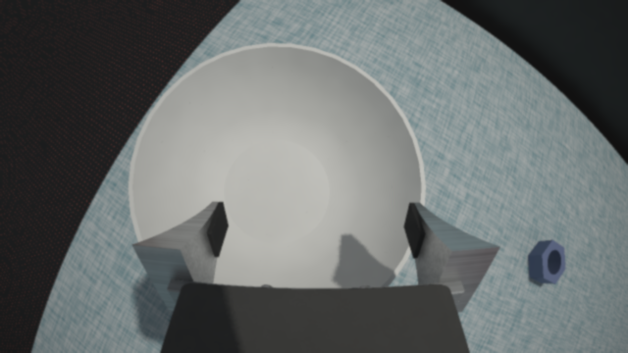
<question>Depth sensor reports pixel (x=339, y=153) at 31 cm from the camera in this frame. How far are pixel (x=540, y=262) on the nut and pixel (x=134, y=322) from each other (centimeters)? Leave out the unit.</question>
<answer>47.4</answer>
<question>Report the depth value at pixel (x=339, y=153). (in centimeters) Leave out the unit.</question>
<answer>31</answer>
